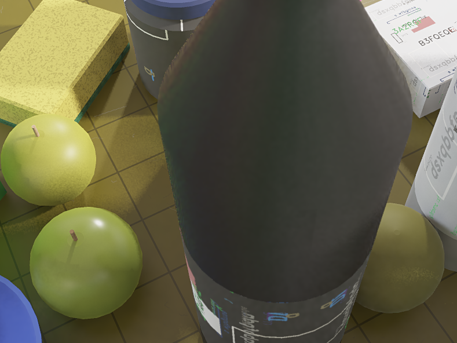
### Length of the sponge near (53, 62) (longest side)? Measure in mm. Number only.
117

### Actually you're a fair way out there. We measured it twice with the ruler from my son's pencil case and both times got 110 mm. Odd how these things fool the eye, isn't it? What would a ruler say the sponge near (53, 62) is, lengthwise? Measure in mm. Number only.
110

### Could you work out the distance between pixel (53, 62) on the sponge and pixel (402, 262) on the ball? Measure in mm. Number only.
274

